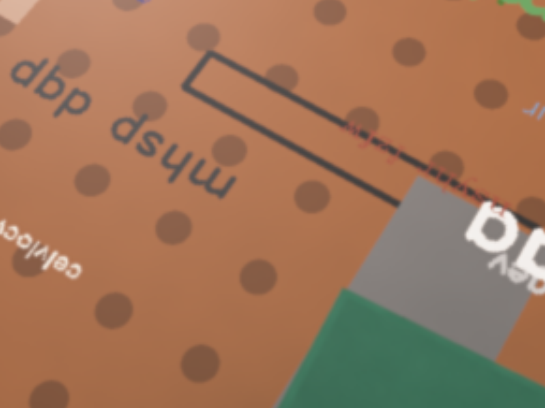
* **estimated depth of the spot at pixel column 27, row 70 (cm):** 18
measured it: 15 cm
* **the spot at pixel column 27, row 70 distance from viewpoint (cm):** 15
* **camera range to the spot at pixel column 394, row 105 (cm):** 14
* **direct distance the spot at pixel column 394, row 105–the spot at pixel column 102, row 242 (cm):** 5
